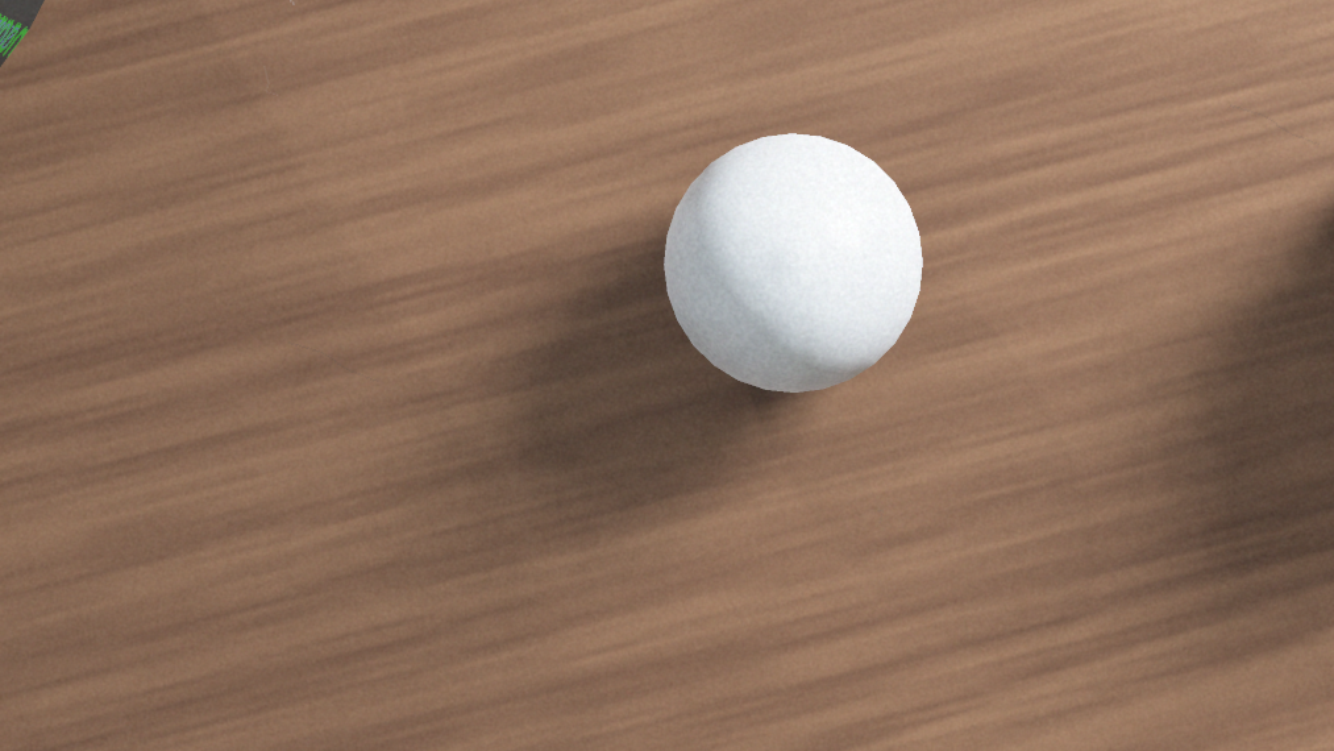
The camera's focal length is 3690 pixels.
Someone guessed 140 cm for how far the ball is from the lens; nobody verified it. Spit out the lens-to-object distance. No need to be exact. 55 cm
